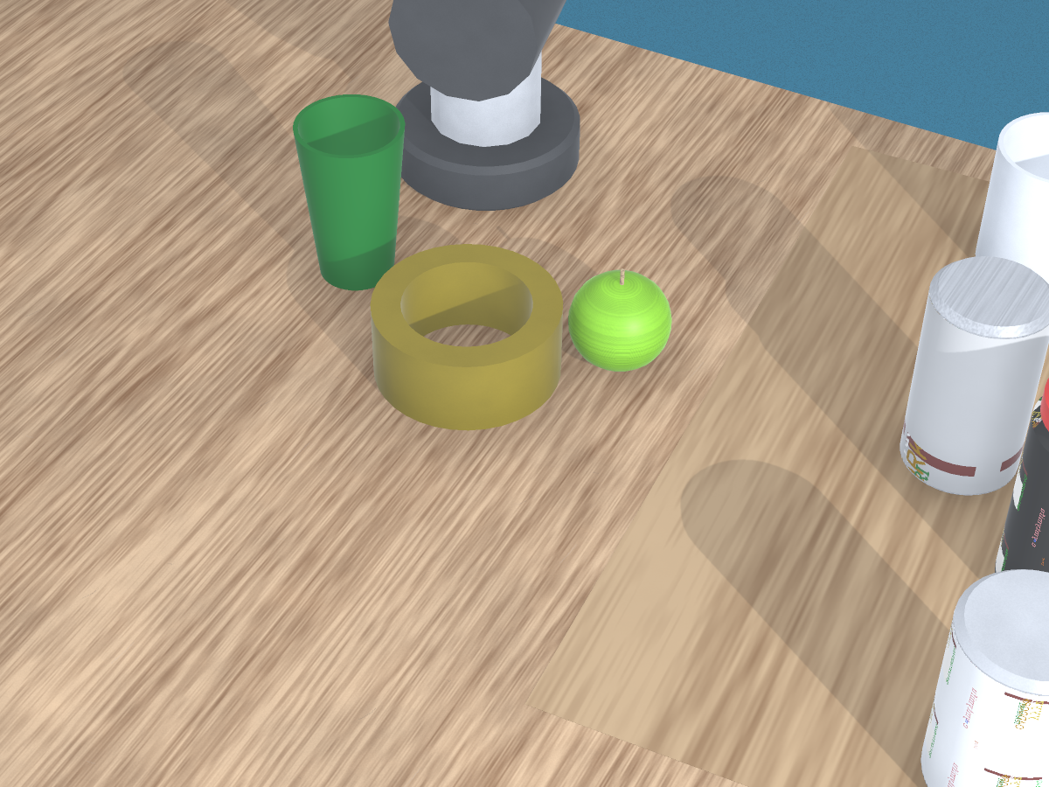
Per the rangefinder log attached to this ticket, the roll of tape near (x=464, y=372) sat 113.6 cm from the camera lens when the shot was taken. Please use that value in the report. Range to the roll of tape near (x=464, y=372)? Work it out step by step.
Distance ≈ 113.6 cm (given)
There's nothing to calculate: the depth is 113.6 cm.
